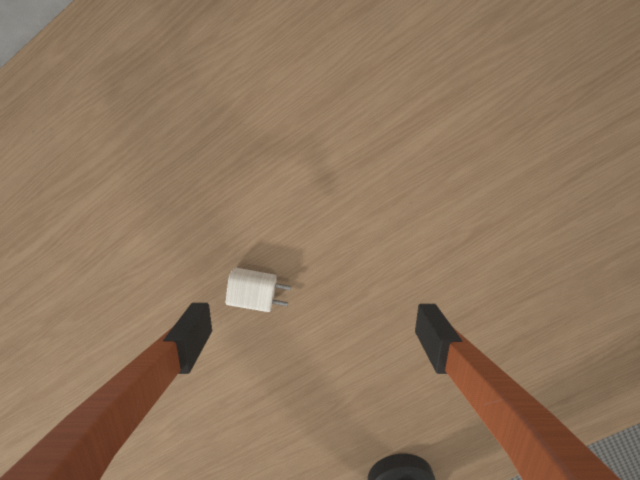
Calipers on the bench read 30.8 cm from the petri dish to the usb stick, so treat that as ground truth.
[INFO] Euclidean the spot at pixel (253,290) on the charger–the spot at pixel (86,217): 18.2 cm
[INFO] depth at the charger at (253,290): 29.3 cm
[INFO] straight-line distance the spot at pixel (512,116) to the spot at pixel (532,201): 8.6 cm
